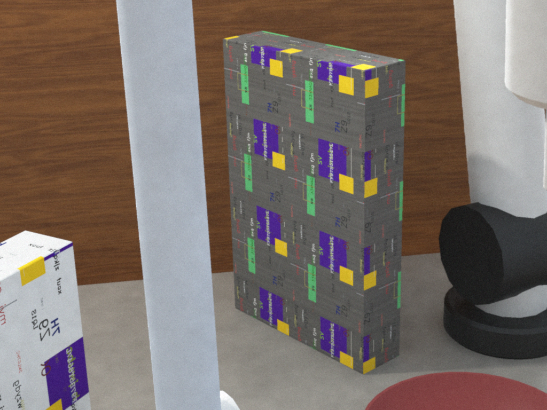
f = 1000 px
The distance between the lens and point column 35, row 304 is 33 inches.
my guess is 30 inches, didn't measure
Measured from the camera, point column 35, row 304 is 33 inches away.
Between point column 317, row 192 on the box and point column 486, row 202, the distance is 7 inches.
